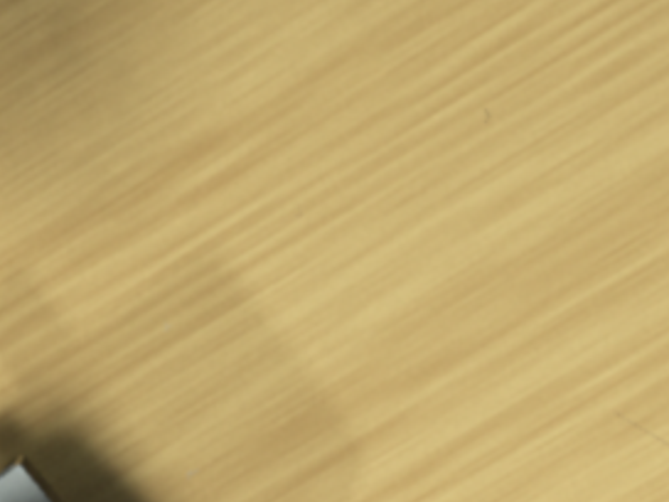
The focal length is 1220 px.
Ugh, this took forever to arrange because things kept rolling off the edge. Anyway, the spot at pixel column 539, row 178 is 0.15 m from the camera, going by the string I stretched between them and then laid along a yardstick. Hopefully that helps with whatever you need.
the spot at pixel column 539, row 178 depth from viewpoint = 0.15 m.
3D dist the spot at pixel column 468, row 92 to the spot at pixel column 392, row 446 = 0.05 m.
